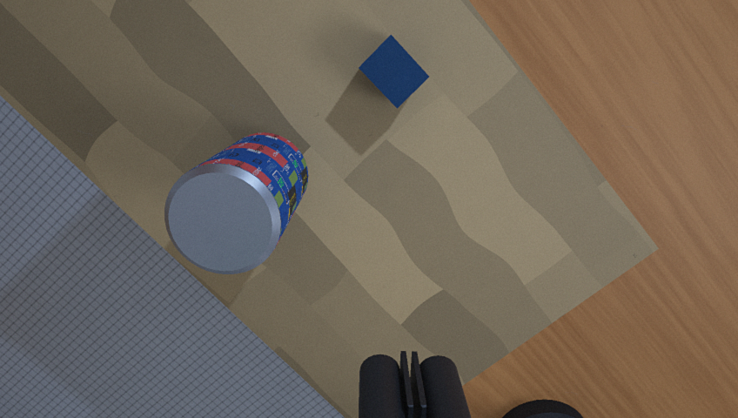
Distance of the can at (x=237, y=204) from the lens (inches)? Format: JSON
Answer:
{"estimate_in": 10.6}
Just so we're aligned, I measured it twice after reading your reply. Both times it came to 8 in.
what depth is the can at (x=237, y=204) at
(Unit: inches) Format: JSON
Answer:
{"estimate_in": 8}
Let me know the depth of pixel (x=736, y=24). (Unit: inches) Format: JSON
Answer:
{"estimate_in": 10.4}
